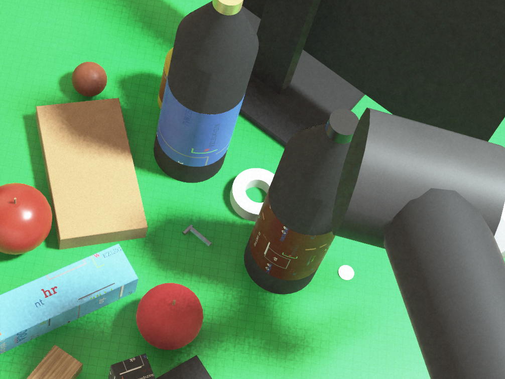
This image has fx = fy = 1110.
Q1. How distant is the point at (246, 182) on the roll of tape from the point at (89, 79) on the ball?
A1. They're about 227 mm apart.

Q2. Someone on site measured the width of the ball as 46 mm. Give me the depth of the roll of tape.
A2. That's 1472 mm.

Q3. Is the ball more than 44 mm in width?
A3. Yes.

